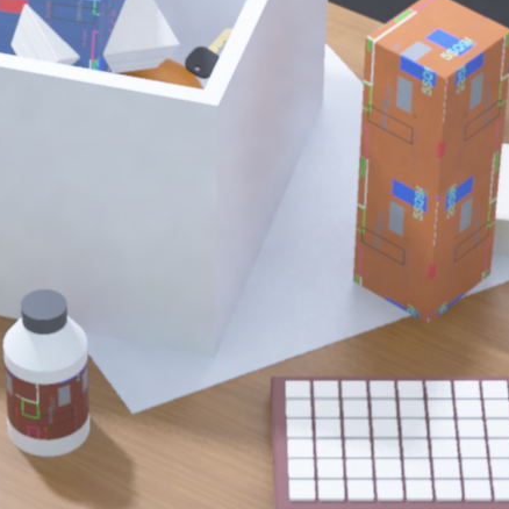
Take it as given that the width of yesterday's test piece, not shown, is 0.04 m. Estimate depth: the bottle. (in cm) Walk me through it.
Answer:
True span ~ 5.4 cm
Endpoints: (5, 374), (87, 370)
Span in pixels = sqrt((87 - 5)**2 + (374 - 370)**2) = 82 px
Focal length ~ 2950 px
Depth = focal length * true span / span in pixels = 2950 * 5.4 / 82 = 194.3 cm
